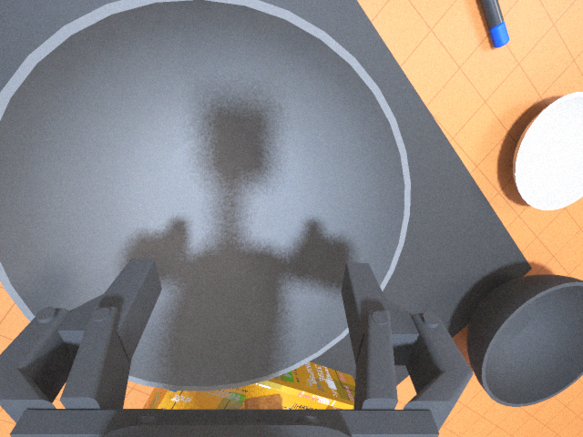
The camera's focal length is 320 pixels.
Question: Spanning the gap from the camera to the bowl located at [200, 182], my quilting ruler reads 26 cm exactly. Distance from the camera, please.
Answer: 26 cm

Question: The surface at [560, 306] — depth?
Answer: 37 cm

